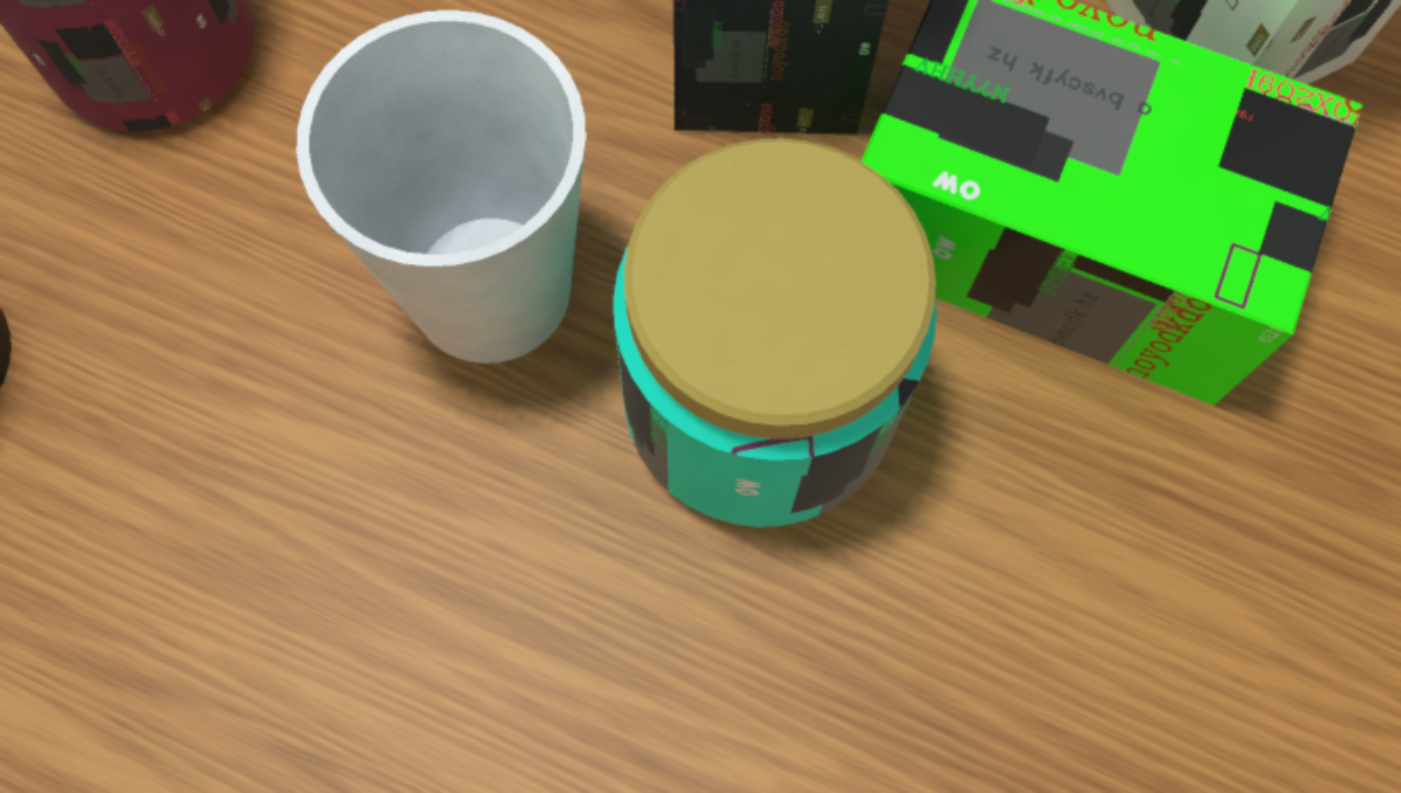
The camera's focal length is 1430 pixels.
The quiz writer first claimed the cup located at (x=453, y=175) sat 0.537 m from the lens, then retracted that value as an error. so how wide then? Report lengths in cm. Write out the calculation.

Depth ~ 39.0 cm
Endpoints: (355, 40), (569, 286)
Size in the image = sqrt((569 - 355)**2 + (286 - 40)**2) = 326 px
Physical size = depth * size in the image / focal length = 39.0 * 326 / 1430 = 8.9 cm
